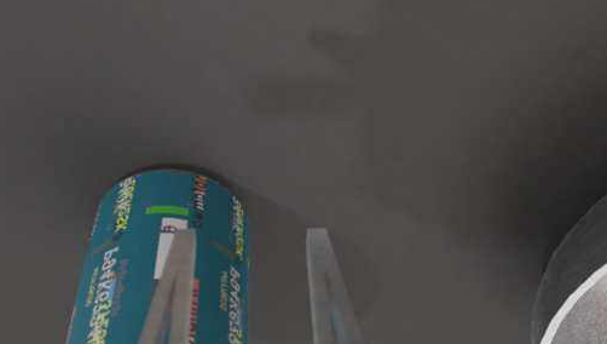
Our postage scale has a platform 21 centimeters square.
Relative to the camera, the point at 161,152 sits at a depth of 23.1 centimeters.
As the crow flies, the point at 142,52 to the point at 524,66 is 11.4 centimeters.
